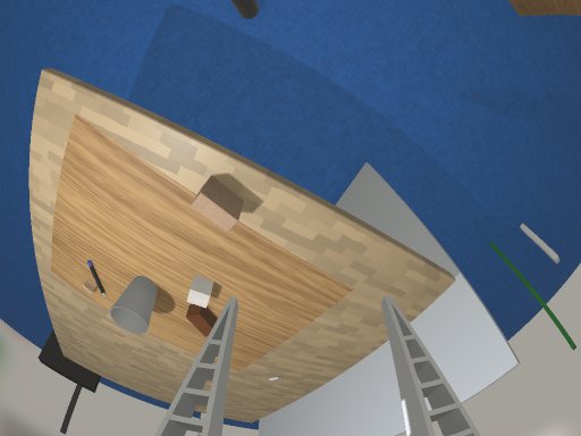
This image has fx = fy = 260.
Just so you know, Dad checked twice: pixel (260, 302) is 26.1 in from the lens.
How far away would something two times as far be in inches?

52.2

